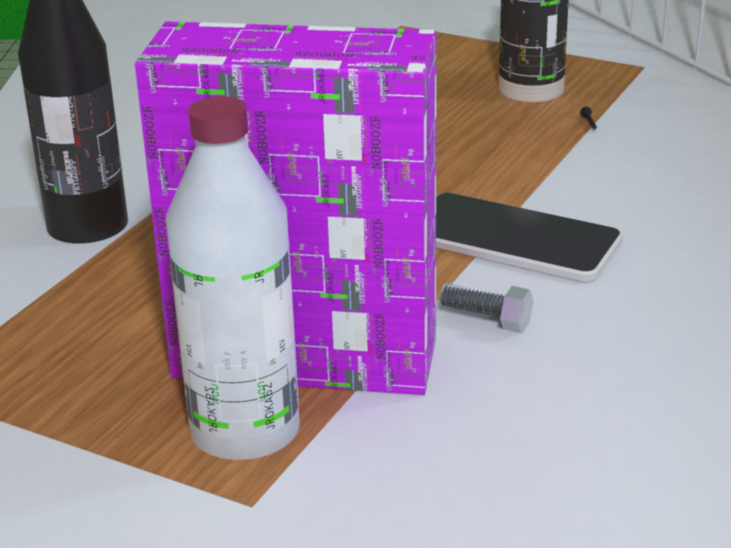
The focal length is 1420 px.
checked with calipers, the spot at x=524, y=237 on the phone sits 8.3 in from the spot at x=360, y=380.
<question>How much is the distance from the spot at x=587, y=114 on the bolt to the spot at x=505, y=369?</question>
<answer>Around 14.9 in.</answer>
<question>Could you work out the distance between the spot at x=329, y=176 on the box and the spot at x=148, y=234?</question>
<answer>Around 11.5 in.</answer>
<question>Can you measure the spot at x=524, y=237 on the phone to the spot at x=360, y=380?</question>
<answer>8.3 in.</answer>
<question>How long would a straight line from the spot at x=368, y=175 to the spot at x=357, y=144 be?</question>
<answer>Around 0.8 in.</answer>
